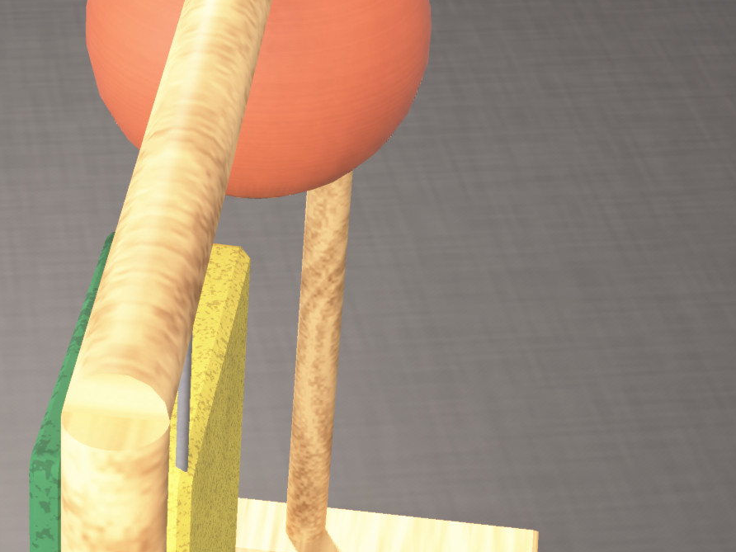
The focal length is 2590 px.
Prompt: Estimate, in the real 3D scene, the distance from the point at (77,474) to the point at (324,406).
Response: 0.526 m

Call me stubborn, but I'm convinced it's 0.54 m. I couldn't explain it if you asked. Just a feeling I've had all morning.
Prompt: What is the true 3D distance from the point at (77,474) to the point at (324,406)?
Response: 0.526 m

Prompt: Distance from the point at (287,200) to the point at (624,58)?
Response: 0.204 m

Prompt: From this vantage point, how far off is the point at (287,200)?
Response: 1.08 m

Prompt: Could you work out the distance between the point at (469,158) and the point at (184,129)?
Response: 0.75 m

